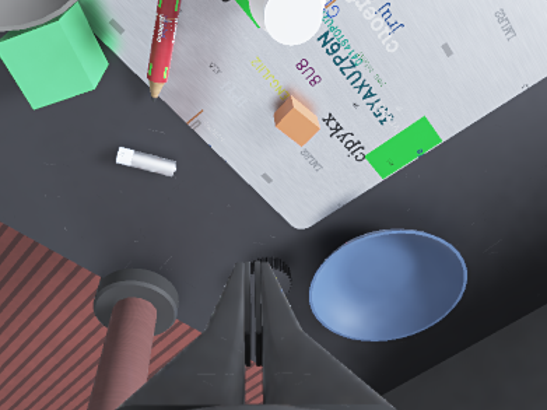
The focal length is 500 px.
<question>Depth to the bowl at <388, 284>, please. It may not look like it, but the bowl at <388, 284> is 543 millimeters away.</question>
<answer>543 millimeters</answer>
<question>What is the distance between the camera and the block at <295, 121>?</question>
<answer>399 millimeters</answer>
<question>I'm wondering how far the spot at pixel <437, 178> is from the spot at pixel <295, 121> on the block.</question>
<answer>156 millimeters</answer>
